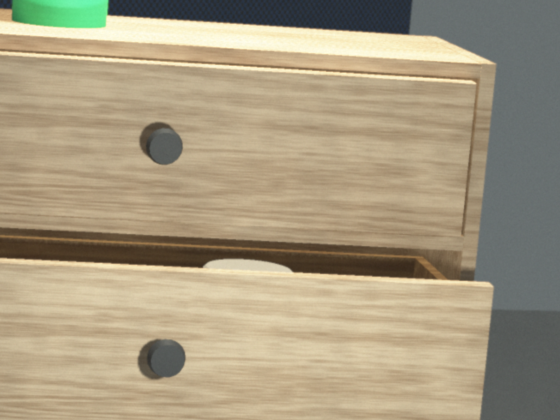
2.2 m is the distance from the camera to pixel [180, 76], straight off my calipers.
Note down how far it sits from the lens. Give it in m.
2.2

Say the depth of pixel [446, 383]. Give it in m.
2.15

